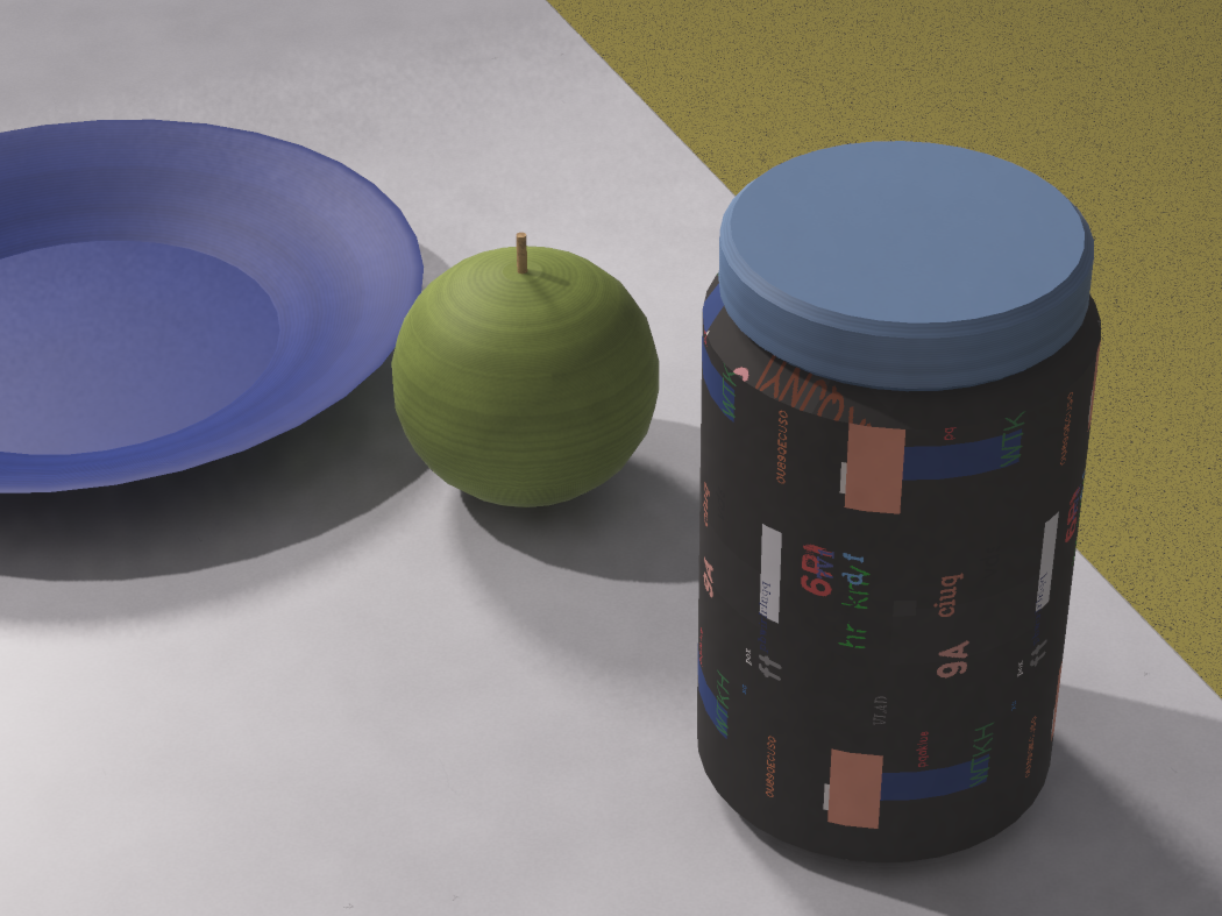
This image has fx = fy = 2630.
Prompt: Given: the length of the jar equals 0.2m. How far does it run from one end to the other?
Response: 0.2m end to end.

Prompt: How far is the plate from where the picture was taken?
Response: The camera is 0.98m from the plate.

